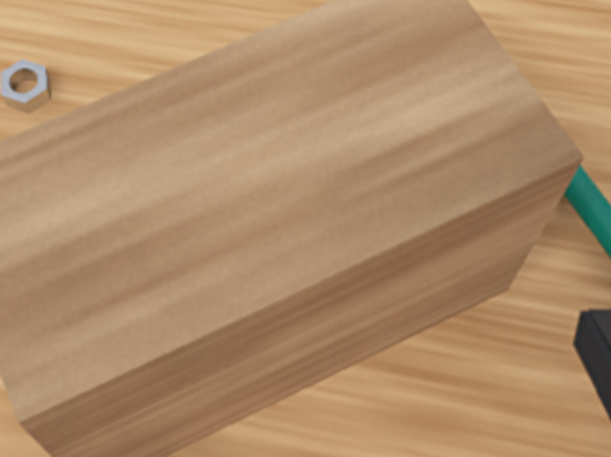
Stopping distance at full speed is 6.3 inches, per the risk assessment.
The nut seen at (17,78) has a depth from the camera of 8.4 inches.
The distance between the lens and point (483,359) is 7.6 inches.
